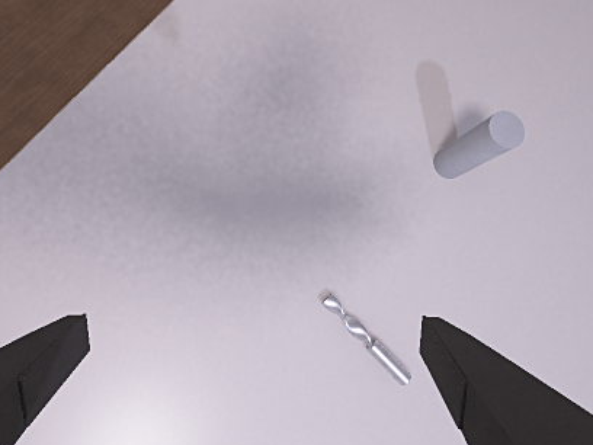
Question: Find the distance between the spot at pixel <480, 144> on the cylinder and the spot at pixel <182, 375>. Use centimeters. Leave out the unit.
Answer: 27

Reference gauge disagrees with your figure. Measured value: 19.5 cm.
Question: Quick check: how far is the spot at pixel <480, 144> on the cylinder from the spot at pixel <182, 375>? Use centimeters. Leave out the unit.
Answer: 19.5

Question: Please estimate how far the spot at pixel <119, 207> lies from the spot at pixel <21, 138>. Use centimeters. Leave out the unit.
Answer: 72.7

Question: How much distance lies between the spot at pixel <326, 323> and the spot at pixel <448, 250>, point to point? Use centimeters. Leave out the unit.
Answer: 8.8

